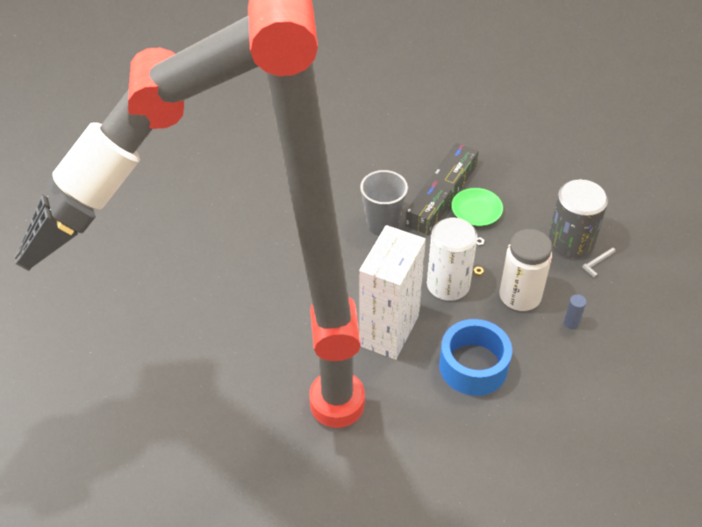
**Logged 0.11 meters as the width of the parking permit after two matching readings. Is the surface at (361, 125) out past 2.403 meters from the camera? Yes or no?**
No.

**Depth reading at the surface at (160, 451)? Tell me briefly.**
Relative to the camera, the surface at (160, 451) sits at a depth of 1.267 meters.

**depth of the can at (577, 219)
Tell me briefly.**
The can at (577, 219) is at a depth of 1.407 meters.

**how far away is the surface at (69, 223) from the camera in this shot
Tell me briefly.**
Relative to the camera, the surface at (69, 223) sits at a depth of 0.972 meters.

